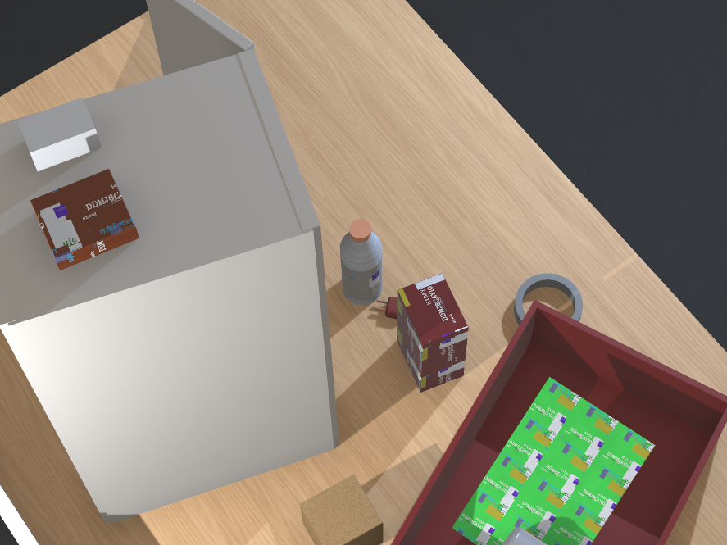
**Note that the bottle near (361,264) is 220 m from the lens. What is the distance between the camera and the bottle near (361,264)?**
About 2.2 m, going by the photo. Is 220 m a typo?

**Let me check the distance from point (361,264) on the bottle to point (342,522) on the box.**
0.4 m

